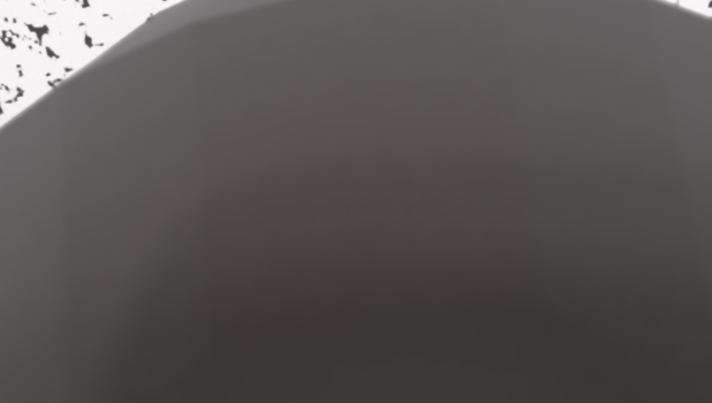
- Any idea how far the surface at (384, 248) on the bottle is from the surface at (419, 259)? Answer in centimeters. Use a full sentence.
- The 3D distance between the surface at (384, 248) on the bottle and the surface at (419, 259) comes to 0.1 centimetres.
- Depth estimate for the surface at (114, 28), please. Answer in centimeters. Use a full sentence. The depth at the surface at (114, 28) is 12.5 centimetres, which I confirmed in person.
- The surface at (114, 28) sits 12.5 centimetres from the camera.
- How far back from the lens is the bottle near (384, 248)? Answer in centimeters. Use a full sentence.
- The camera is separated from the bottle near (384, 248) by 1.8 centimetres.
